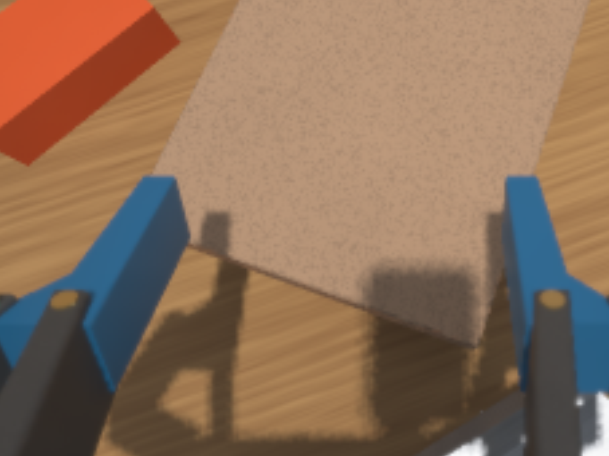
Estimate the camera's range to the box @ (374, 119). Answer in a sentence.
The box @ (374, 119) has a depth from the camera of 230 mm.
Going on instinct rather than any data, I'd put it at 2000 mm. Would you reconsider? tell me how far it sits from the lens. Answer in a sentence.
The box @ (374, 119) sits 230 mm from the camera.
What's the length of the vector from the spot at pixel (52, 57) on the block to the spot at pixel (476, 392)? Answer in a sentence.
The direct distance between the spot at pixel (52, 57) on the block and the spot at pixel (476, 392) works out to 191 mm.
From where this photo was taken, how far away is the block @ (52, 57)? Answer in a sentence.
The camera is separated from the block @ (52, 57) by 261 mm.
